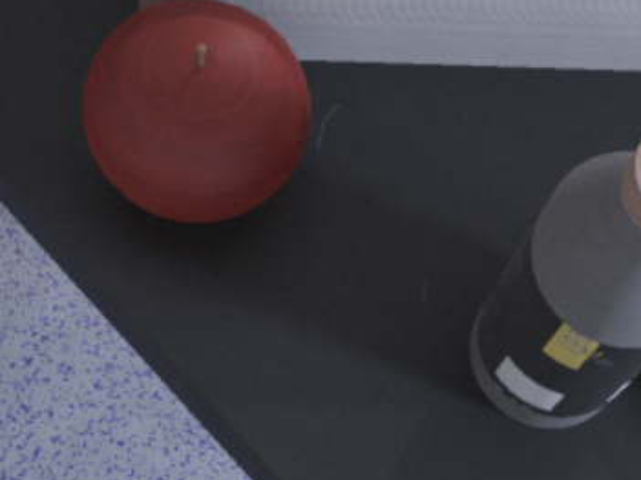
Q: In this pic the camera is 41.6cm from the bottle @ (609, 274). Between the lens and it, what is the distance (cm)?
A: 41.6cm
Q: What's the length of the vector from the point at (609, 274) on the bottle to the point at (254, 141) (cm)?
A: 13cm
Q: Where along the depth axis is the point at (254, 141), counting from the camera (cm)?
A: 49.2cm
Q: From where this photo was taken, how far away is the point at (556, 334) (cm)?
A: 45.2cm
